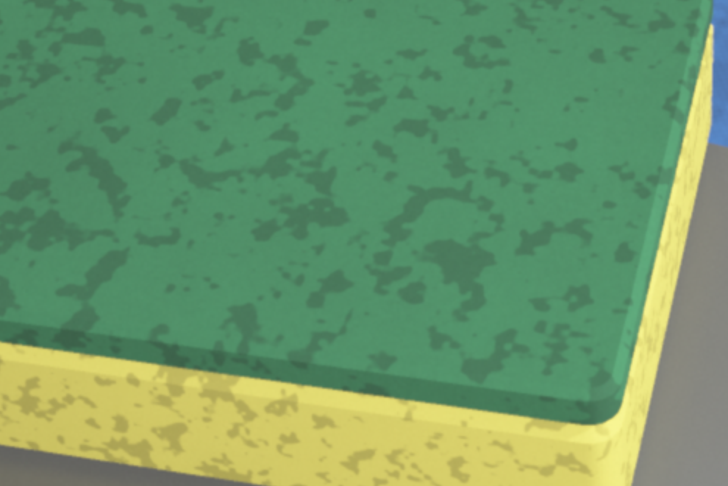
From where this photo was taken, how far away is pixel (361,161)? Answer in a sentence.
It's roughly 27.9 centimeters from the lens.
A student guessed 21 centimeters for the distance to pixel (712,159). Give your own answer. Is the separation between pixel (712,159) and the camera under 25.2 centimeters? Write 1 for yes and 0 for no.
0
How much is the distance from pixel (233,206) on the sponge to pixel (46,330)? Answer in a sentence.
They're about 2.7 centimeters apart.
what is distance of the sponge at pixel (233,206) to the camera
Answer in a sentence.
Its depth is about 27.6 centimeters.
